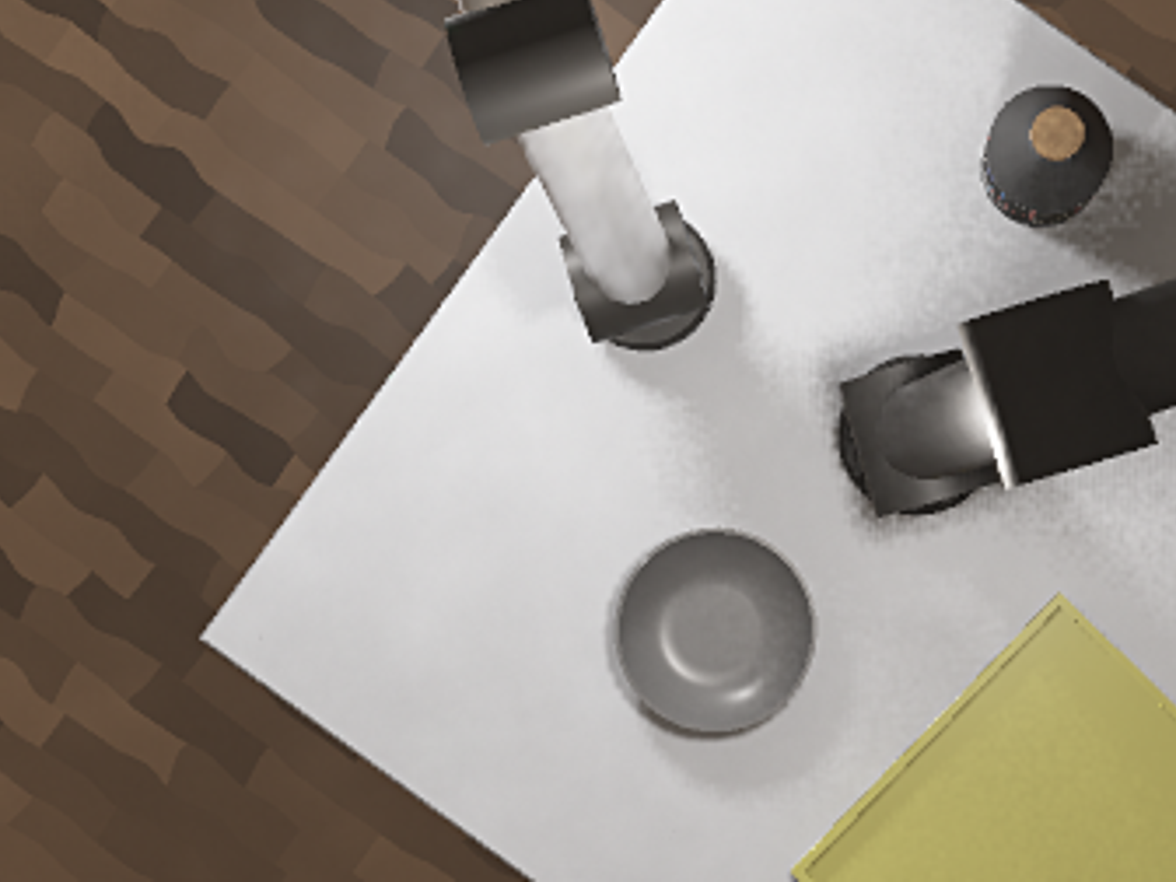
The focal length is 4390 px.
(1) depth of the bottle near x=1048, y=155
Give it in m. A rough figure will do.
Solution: It's 2.5m away.
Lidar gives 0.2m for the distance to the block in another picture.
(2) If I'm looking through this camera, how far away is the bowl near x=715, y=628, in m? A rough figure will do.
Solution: The bowl near x=715, y=628 sits about 2.8m away.
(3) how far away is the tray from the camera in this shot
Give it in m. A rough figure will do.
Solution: 2.8m from the camera.
